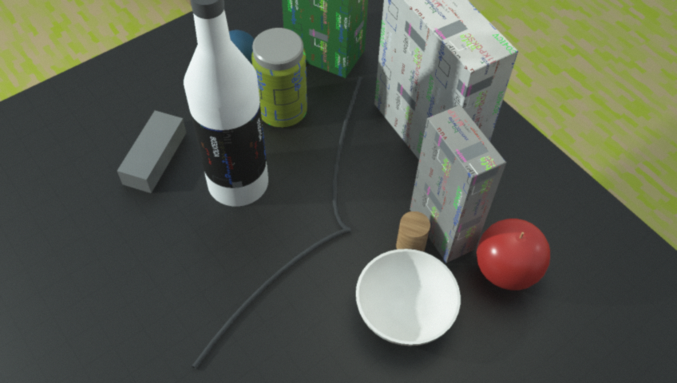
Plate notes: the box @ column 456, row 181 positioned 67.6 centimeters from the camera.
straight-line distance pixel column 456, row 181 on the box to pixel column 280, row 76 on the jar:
24.3 centimeters
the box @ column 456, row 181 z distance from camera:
67.6 centimeters
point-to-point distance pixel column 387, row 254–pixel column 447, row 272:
6.4 centimeters
